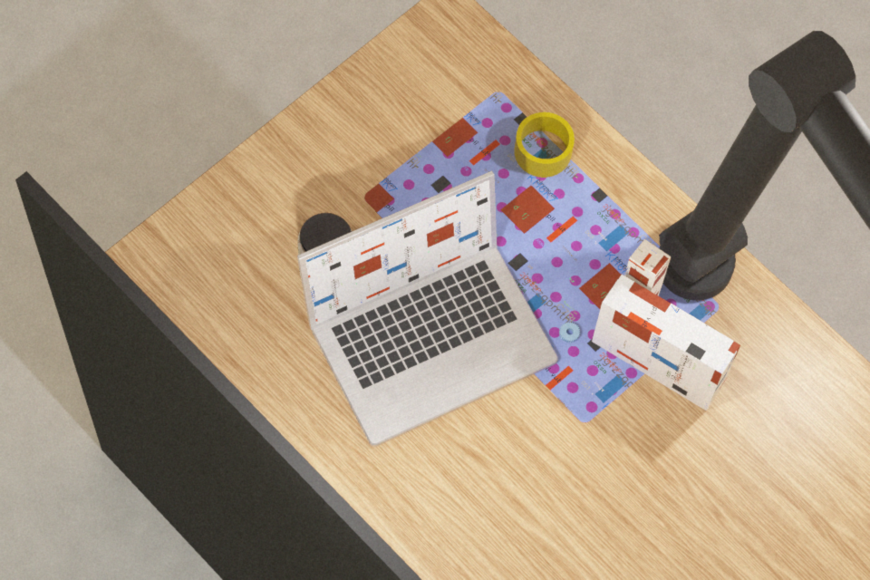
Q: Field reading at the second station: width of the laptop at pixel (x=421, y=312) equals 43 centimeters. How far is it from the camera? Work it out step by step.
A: True size = 43.0 cm (from the question)
Edges: (325, 356), (511, 275)
Size in the image = √((511 - 325)² + (356 - 275)²) = 203 px
Focal length ≈ 2160 px
Distance = focal length · true size / size in the image = 2160 · 43.0 / 203 = 457.5 cm
